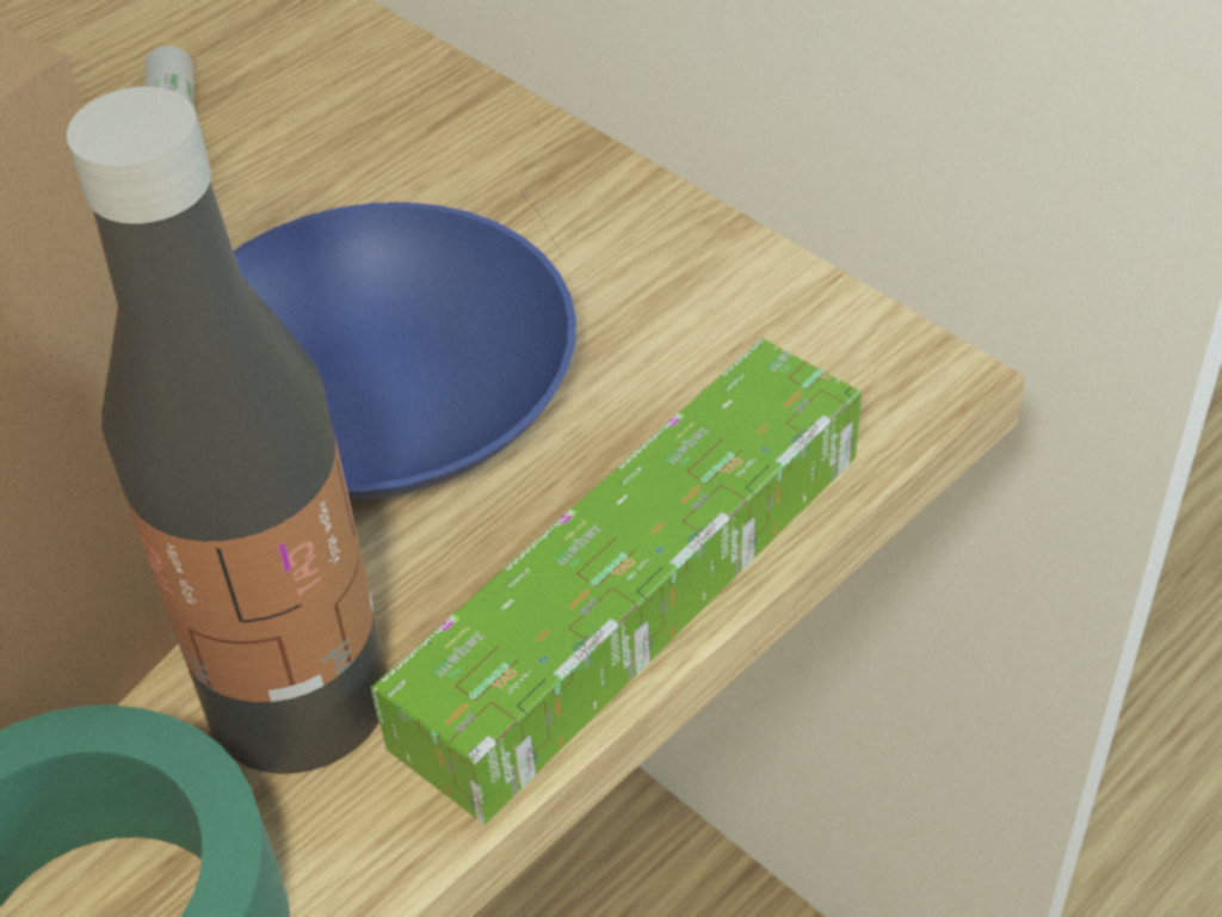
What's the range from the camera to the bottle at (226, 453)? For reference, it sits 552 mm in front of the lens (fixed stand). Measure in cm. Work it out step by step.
Distance from the camera ≈ 55.2 cm (your figure)
So the depth is 55.2 cm.
